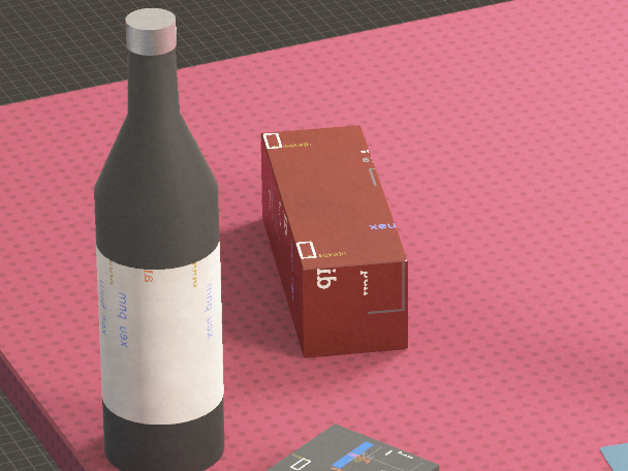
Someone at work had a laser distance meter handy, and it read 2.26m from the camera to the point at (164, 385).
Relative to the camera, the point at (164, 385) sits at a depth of 2.26m.
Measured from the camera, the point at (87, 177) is 2.58m away.
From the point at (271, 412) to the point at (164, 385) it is 0.1m.
